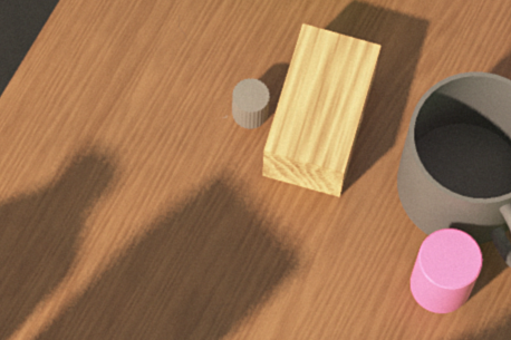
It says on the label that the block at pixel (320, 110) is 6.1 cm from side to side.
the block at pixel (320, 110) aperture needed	6.1 cm
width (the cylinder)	4.4 cm
